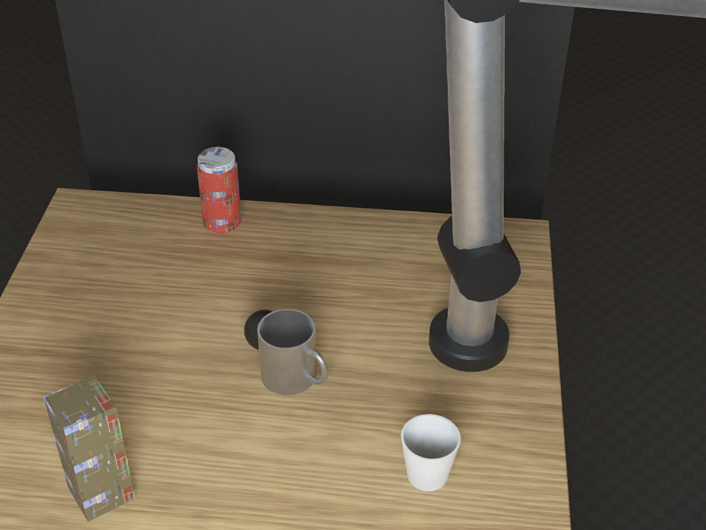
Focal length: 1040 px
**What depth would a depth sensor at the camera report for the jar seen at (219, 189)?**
1.86m

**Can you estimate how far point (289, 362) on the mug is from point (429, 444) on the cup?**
0.25m

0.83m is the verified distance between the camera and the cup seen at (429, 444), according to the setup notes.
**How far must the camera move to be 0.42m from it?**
0.41m

